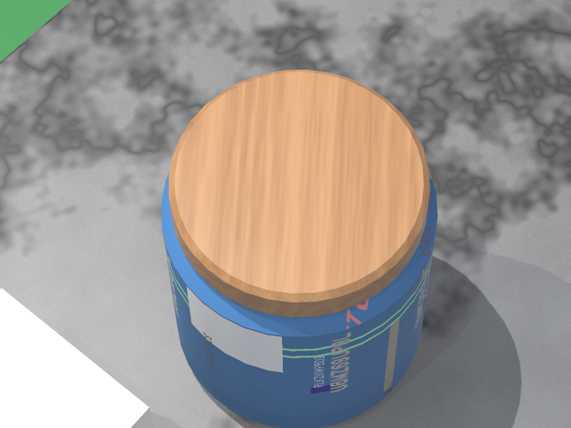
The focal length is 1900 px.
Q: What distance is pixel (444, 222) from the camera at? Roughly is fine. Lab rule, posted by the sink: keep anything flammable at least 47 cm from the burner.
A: Around 68 cm
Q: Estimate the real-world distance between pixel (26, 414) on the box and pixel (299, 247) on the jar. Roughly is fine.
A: Around 10 cm
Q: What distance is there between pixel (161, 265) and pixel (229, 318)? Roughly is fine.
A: Around 11 cm
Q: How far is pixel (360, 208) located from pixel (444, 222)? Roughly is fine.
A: Around 12 cm
